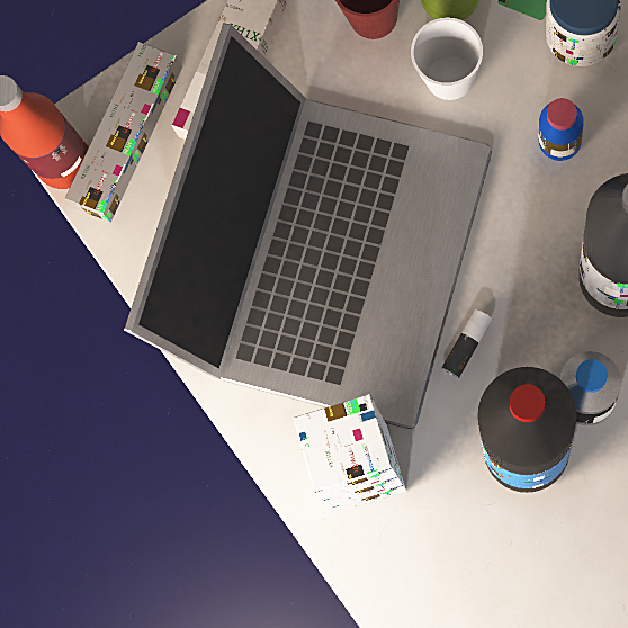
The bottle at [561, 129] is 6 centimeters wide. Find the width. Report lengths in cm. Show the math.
Physical size ≈ 6.0 cm (given)
There's nothing to calculate: the width is 6.0 cm.
